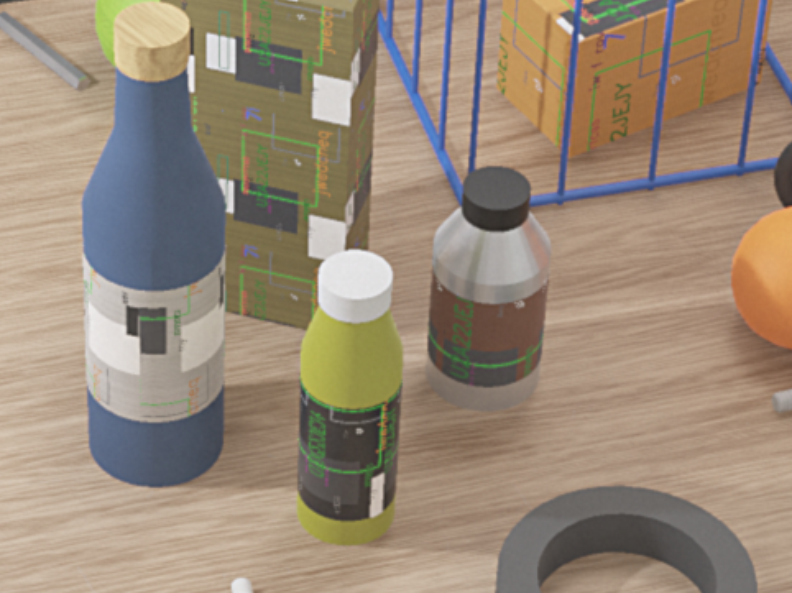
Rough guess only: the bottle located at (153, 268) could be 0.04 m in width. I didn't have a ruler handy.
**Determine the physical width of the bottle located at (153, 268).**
Around 0.06 m, I'd say.

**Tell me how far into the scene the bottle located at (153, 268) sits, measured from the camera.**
About 1.41 m from the camera.

